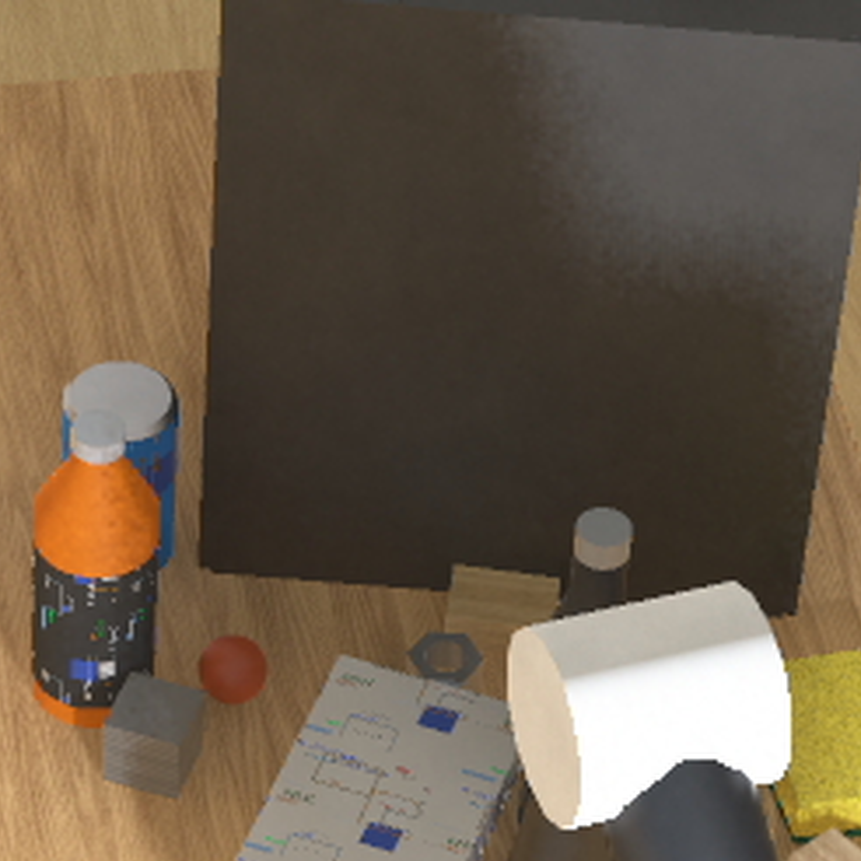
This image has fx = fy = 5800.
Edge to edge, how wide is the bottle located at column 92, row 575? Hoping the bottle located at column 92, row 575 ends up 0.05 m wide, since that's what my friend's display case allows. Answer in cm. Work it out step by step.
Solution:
Distance: about 321.0 cm
Edge pixels: (33, 568), (155, 568)
Apparent size = 155 - 33 = 122 px
Real size = distance * apparent size / focal length = 321.0 * 122 / 5800 = 6.8 cm
